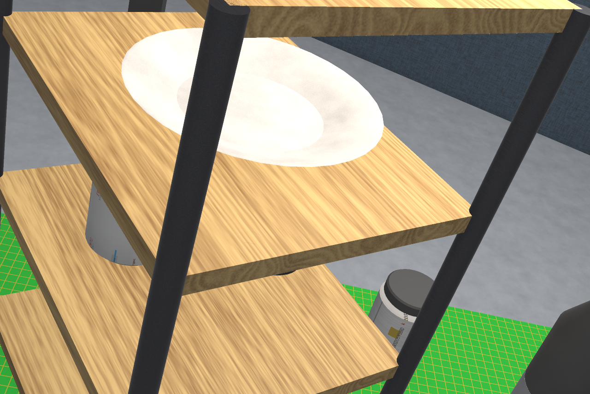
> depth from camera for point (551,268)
Estimated at 96.6 inches.
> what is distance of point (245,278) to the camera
19.9 inches, roughly.
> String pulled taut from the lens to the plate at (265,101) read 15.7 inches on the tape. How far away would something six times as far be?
That comes to 94.2 inches.
